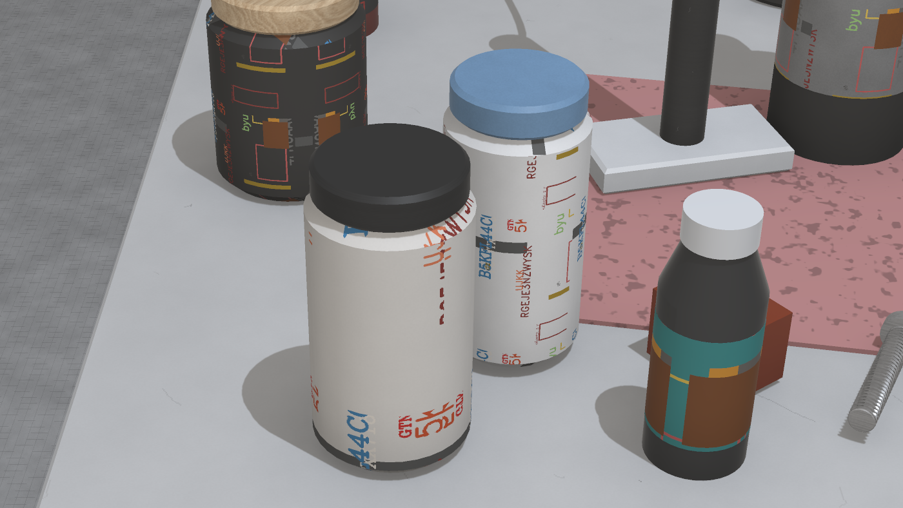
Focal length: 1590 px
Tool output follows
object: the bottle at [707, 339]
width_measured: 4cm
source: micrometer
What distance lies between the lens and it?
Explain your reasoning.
Actual size ≈ 4.0 cm (given)
Edges: (653, 327), (762, 341)
Size in the image = √((762 − 653)² + (341 − 327)²) = 110 px
Distance = focal length × actual size / size in the image = 1590 × 4.0 / 110 = 57.8 cm
